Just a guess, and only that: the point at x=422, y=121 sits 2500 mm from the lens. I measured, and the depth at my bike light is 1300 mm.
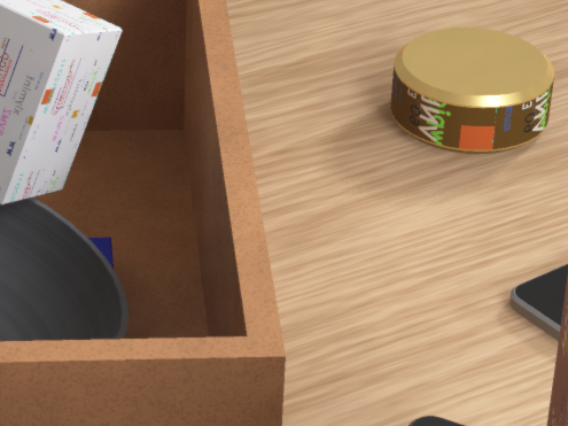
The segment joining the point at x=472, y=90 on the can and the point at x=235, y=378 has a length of 388 mm.
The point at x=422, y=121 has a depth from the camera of 1158 mm.
